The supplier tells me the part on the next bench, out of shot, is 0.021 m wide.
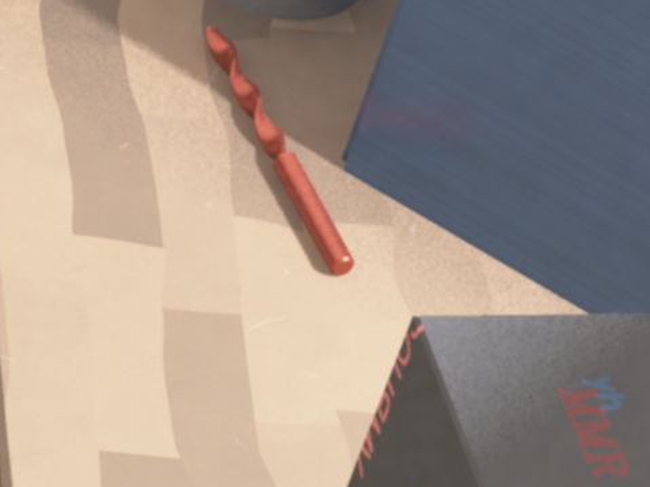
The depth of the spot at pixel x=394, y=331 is 1.079 m.
